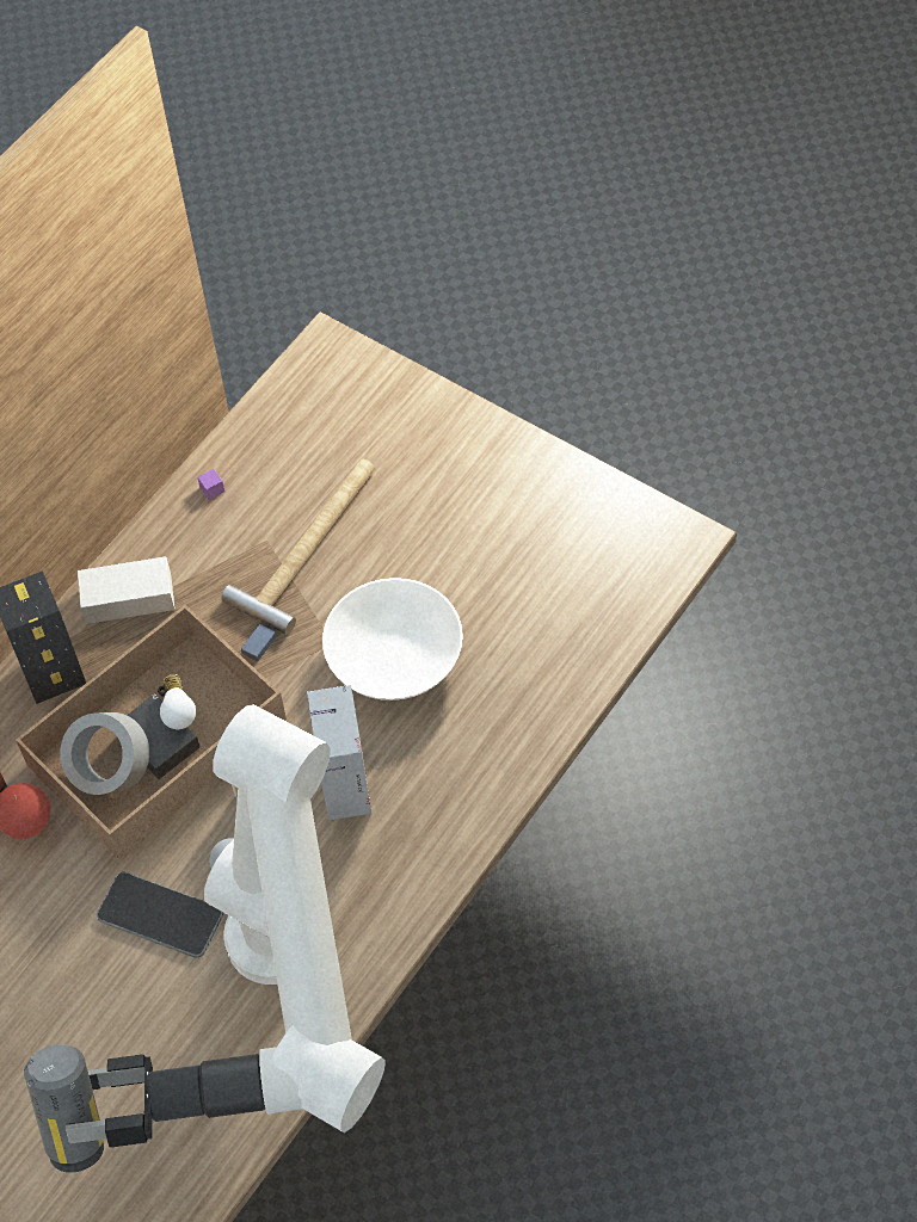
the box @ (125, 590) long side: 0.13 meters
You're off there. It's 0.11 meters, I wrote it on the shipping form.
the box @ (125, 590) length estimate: 0.11 meters
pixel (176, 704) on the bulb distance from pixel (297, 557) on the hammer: 0.27 meters
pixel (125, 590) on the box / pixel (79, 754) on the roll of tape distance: 0.23 meters
